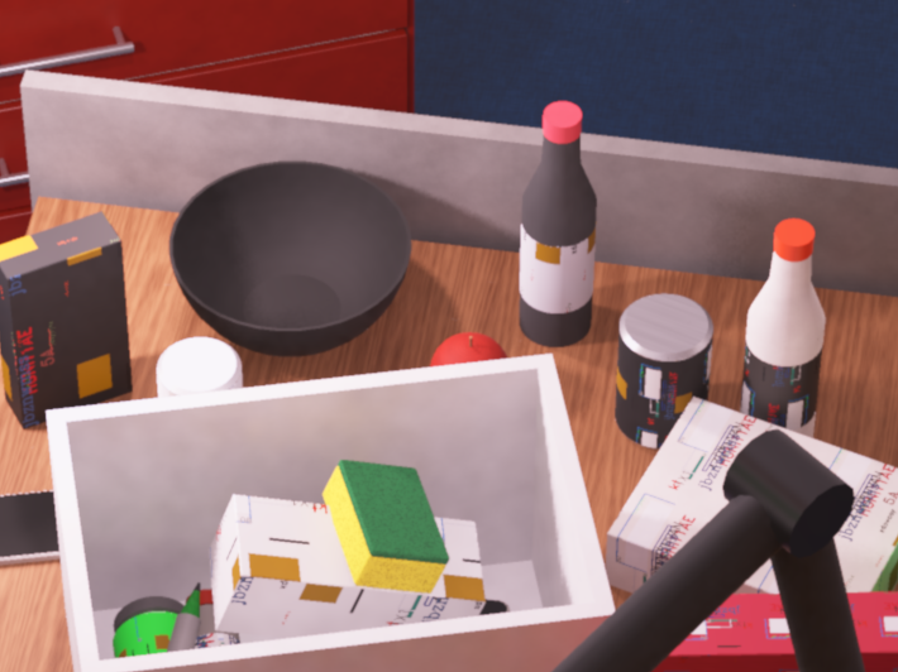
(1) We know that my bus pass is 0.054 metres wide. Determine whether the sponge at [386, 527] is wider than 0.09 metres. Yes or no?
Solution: No
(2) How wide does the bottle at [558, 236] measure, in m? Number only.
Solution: 0.06
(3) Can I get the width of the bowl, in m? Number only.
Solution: 0.2
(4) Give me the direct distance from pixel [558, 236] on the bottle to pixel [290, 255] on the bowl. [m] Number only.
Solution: 0.27
